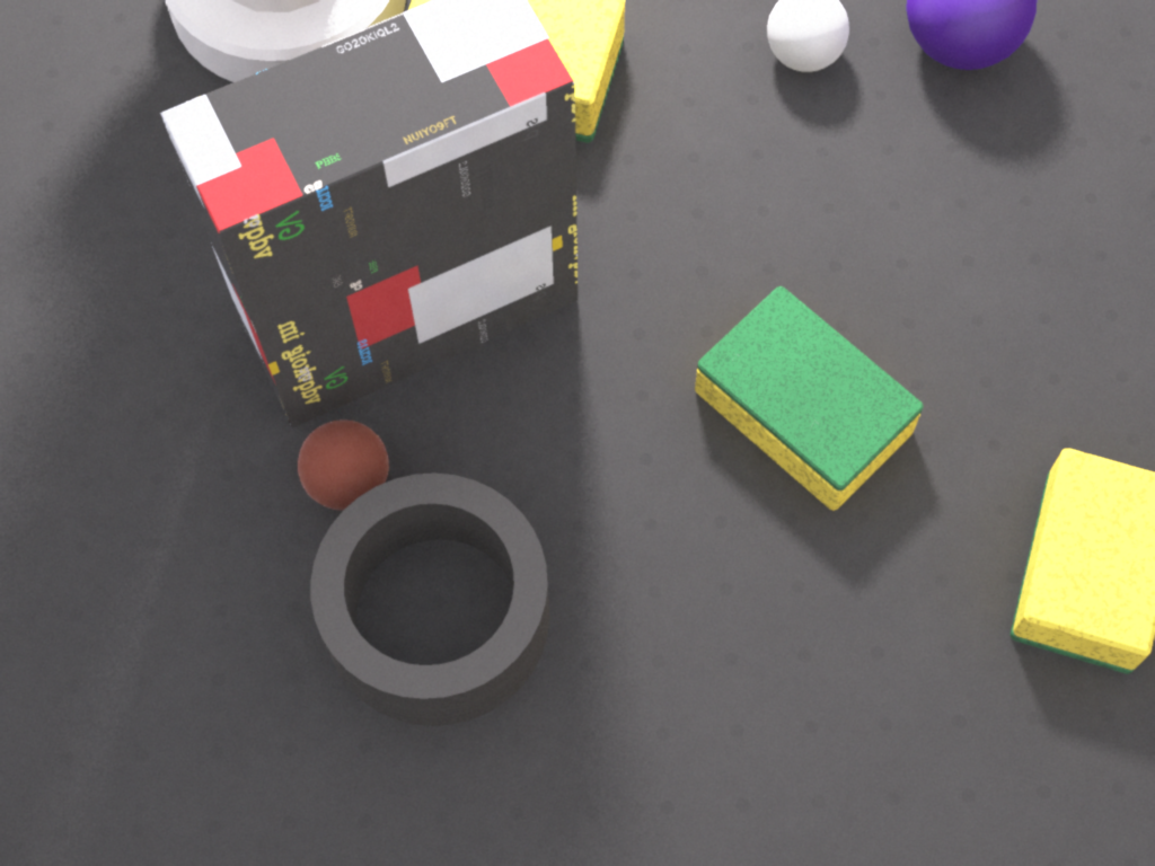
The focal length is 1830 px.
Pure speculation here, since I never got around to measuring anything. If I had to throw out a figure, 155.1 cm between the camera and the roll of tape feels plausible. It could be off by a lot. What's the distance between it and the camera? 84.7 cm
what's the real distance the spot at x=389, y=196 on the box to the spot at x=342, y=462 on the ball 14.6 cm
